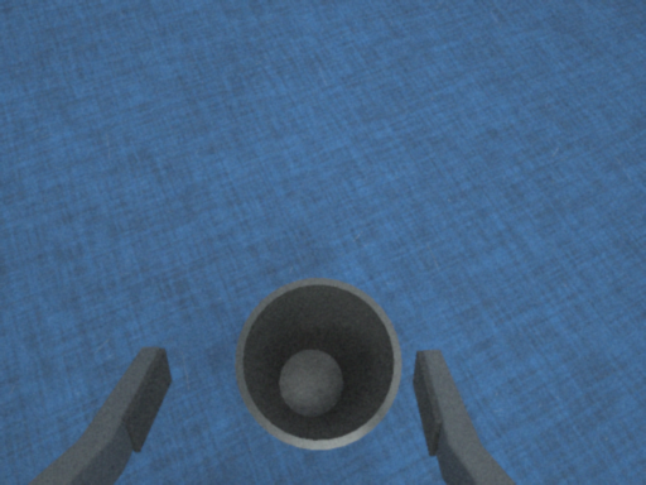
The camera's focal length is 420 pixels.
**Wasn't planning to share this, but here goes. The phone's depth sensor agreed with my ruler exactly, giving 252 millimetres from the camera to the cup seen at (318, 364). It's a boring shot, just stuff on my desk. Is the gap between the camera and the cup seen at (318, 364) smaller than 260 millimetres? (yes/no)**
yes

